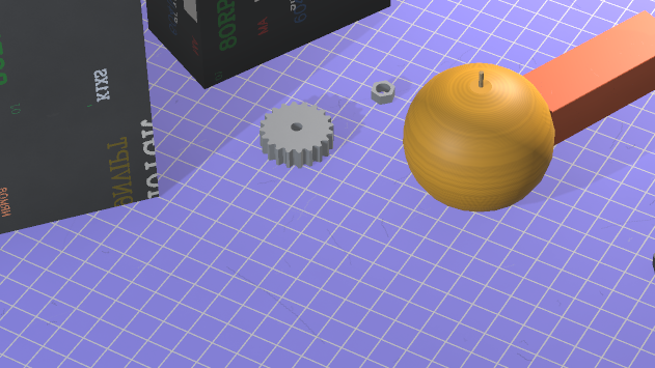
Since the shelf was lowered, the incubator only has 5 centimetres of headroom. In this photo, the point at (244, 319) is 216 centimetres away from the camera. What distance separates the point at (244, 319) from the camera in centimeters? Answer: 216
